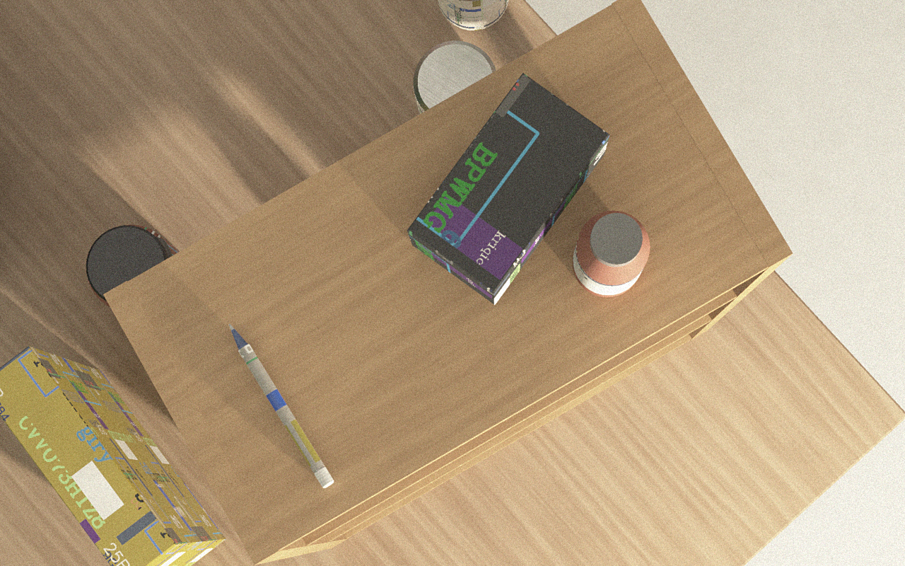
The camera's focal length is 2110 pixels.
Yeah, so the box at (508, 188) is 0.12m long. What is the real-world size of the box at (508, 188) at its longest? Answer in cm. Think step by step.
Real size = 12.0 cm (your figure)
So the length is 12.0 cm.
